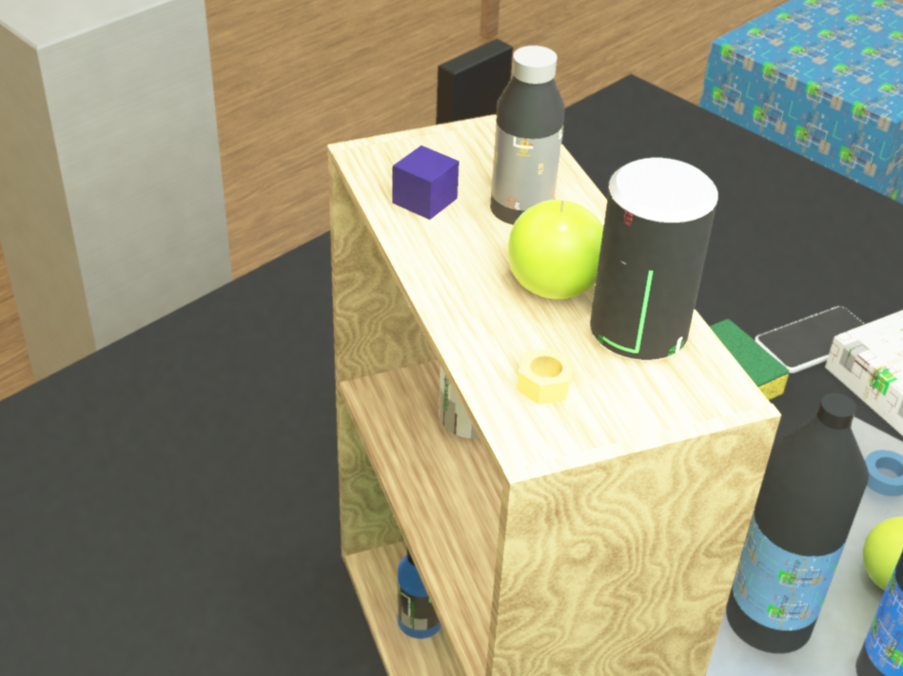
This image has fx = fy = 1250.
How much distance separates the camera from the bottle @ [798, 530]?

Around 1153 mm

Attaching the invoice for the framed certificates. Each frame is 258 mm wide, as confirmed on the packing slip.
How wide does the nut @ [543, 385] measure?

Around 33 mm

